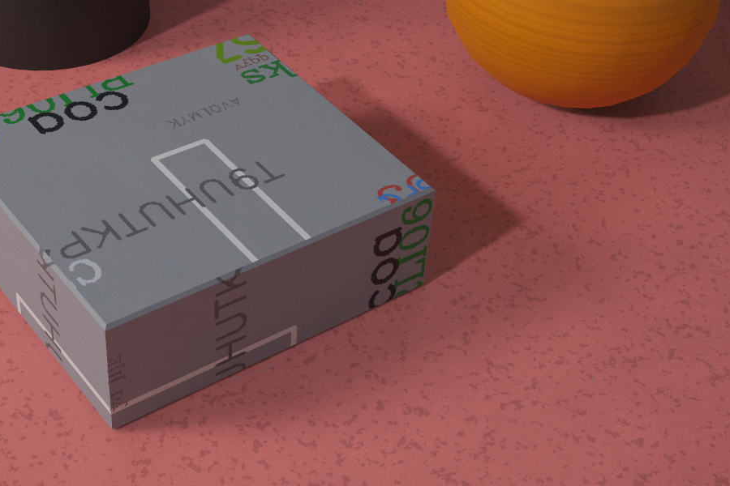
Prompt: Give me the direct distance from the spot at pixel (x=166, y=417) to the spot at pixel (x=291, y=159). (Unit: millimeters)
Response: 65 mm.

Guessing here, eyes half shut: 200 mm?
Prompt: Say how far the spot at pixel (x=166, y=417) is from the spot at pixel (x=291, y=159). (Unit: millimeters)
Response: 65 mm.

